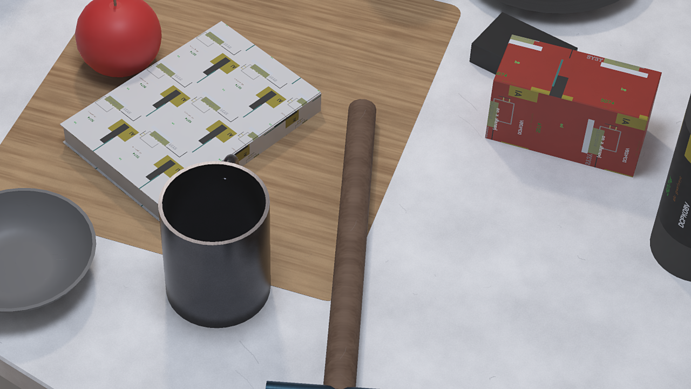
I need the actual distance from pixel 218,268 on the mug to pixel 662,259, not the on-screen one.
Approx. 37.5cm.
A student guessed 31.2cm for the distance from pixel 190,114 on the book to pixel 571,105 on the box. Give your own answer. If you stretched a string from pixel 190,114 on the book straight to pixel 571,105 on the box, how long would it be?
Approx. 33cm.
